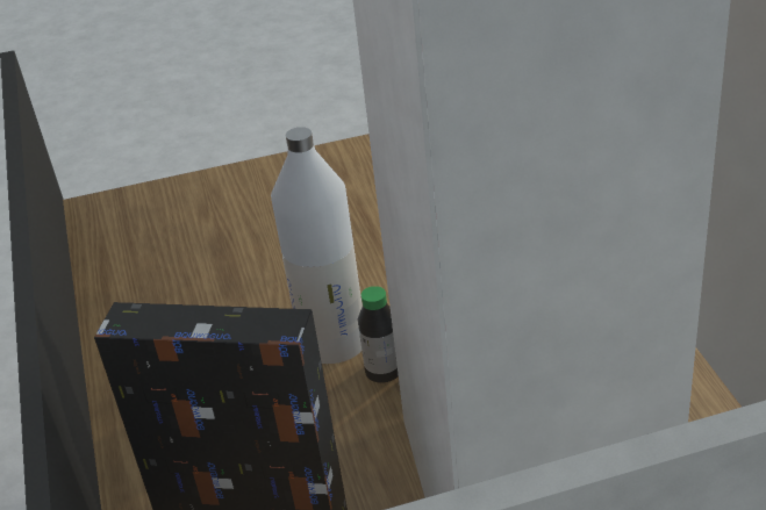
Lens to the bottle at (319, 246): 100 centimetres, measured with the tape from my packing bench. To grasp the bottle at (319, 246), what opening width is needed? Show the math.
Distance from the camera = 100.0 cm (your figure)
Edges: (281, 252), (351, 238)
Size in the image = √((351 - 281)² + (252 - 238)²) = 71 px
Focal length ≈ 1160 px
Real size = distance from the camera × size in the image / focal length = 100.0 × 71 / 1160 = 6.1 cm
